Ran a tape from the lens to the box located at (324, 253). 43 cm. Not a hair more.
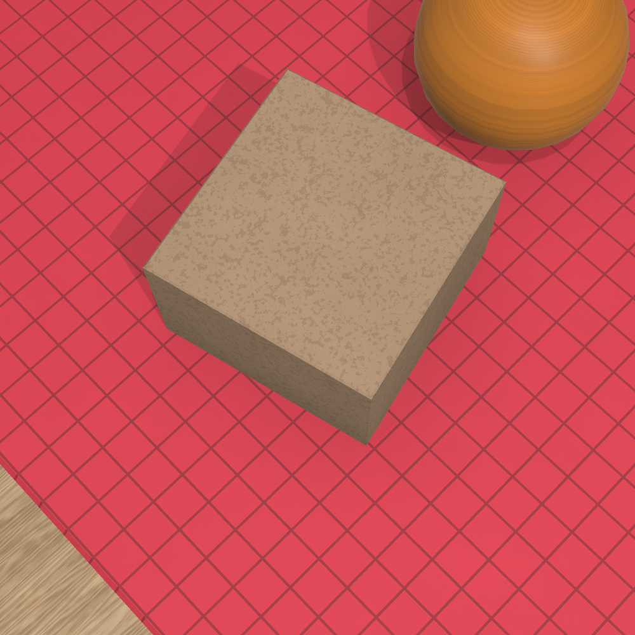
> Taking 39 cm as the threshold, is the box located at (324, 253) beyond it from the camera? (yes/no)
Yes.
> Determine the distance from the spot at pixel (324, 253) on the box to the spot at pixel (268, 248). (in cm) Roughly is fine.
2 cm.
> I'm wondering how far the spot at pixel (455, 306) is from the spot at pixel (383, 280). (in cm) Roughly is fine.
8 cm.
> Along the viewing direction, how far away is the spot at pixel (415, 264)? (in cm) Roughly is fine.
43 cm.
